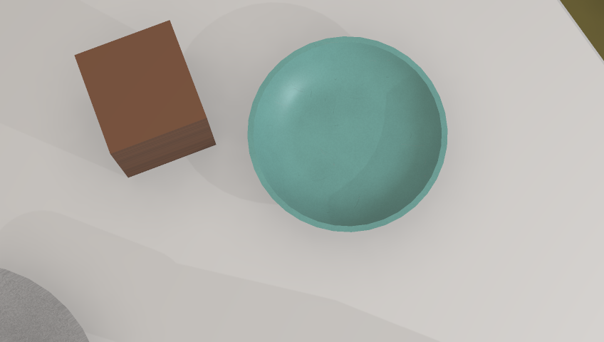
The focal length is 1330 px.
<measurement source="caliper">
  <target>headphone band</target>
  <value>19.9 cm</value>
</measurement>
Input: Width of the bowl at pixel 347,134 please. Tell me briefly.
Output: roughly 10.1 cm
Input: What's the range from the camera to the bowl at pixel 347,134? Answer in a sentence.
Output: It's 69 cm away.
